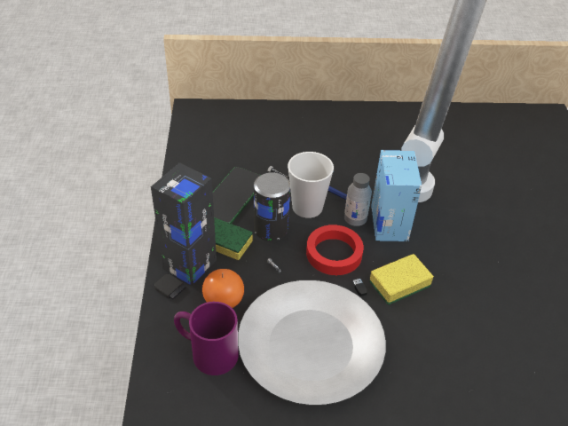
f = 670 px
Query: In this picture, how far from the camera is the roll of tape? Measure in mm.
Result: 1200 millimeters
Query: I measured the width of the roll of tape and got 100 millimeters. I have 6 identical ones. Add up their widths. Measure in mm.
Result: 600 millimeters
